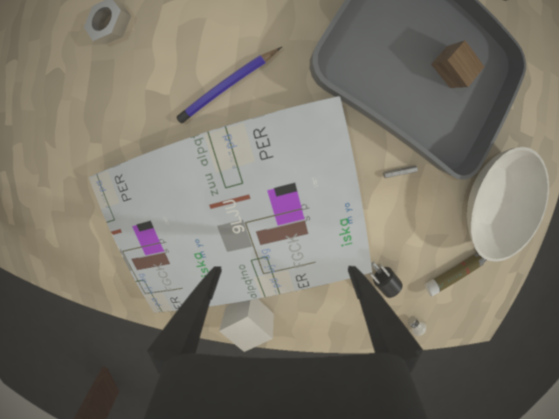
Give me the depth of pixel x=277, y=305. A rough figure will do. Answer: 29 centimeters
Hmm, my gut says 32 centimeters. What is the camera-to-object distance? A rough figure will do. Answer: 29 centimeters
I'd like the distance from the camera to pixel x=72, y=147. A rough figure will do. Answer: 23 centimeters
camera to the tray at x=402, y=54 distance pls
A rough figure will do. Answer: 19 centimeters
